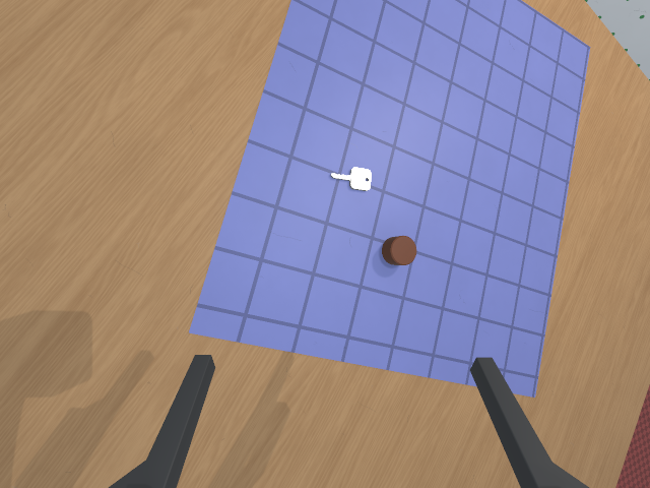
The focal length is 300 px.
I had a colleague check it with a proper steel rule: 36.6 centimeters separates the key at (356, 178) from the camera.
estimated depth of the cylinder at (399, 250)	35.6 centimeters
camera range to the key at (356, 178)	36.6 centimeters
